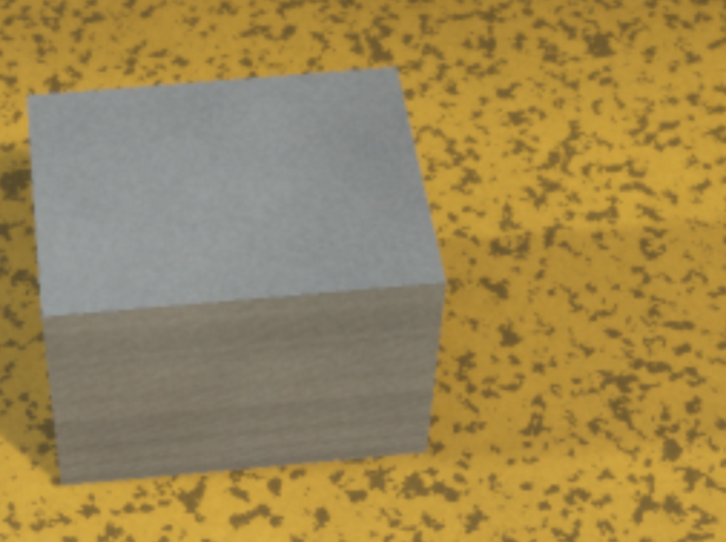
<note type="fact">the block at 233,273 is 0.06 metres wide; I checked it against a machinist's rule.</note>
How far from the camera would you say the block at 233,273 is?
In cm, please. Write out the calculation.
True size = 6.0 cm, as given
Endpoints: (42, 290), (440, 258)
Size in pixels = sqrt((440 - 42)^2 + (290 - 258)^2) = 399 px
Focal length: about 2090 px
Depth = focal length * true size / size in pixels = 2090 * 6.0 / 399 = 31.4 cm
